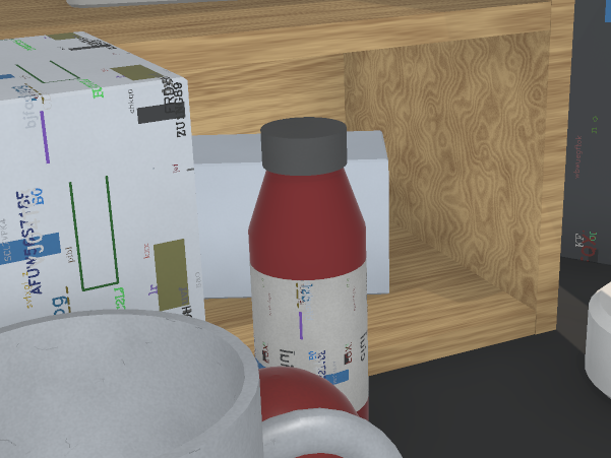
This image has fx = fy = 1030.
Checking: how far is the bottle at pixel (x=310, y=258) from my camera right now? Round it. about 35 centimetres
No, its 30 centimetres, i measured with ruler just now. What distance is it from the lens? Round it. 30 centimetres
